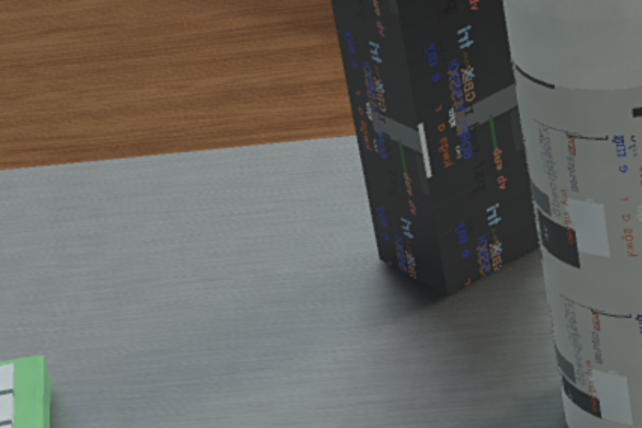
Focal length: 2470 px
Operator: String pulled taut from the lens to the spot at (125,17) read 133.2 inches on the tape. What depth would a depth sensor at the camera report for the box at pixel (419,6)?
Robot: roughly 37 inches
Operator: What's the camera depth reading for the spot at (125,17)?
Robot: 133.2 inches
